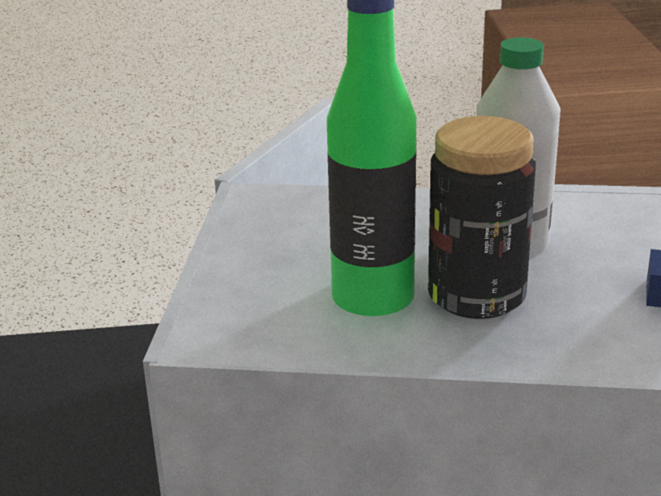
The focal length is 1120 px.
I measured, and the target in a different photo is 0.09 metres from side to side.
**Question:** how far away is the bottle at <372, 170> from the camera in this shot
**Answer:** 0.73 metres

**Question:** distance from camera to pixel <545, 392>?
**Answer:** 0.717 metres

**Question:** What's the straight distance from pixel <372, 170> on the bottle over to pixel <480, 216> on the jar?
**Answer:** 0.077 metres

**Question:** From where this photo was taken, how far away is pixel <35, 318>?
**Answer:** 2.772 metres

